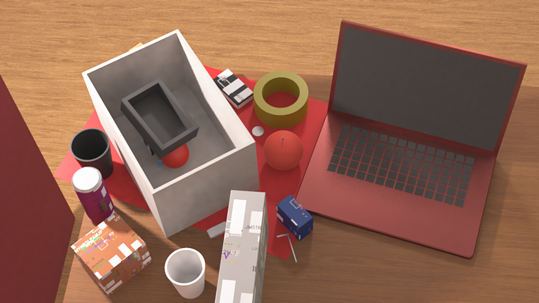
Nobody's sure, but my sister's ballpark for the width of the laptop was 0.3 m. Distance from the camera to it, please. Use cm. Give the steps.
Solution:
True size ≈ 34.1 cm
Edge pixels: (325, 116), (495, 160)
Apparent size = sqrt((495 - 325)^2 + (160 - 116)^2) = 176 px
Focal length ≈ 810 px
Depth = focal length * true size / apparent size = 810 * 34.1 / 176 = 156.9 cm
